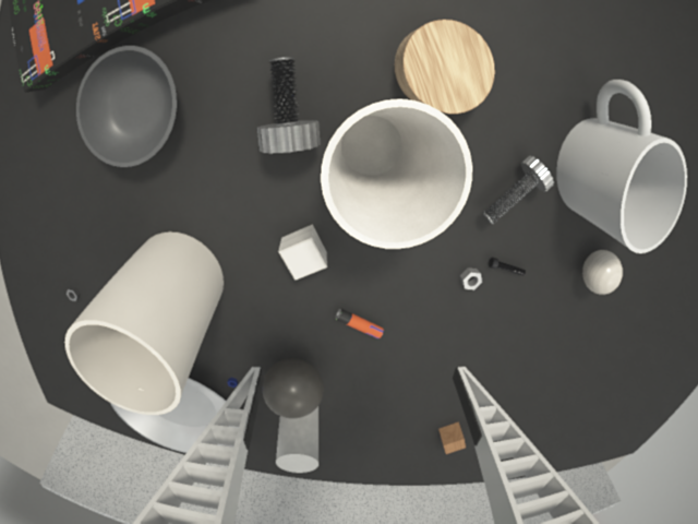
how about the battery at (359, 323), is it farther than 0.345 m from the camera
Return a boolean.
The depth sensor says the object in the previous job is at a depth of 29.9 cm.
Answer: false
